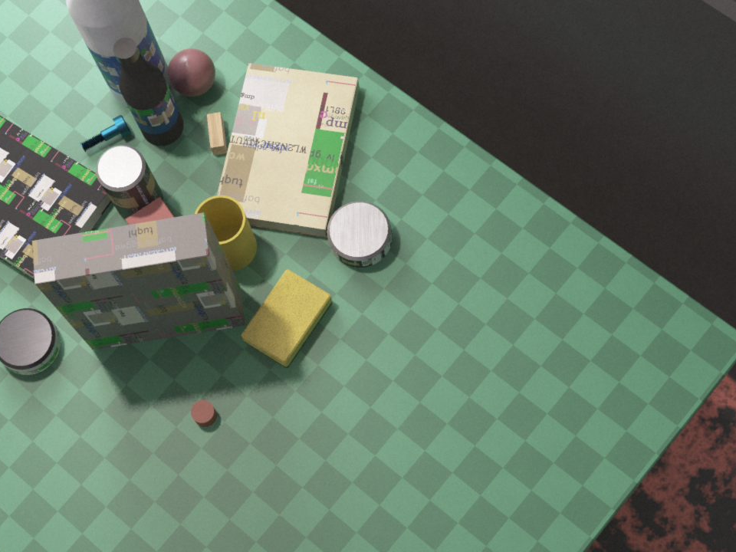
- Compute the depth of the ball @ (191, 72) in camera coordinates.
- ~2.02 meters
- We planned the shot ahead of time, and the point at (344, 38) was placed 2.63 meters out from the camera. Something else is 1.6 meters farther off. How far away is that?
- 4.23 meters
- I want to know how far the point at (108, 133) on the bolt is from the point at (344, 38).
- ~0.65 meters
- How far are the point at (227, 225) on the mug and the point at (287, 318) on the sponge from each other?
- ~0.17 meters
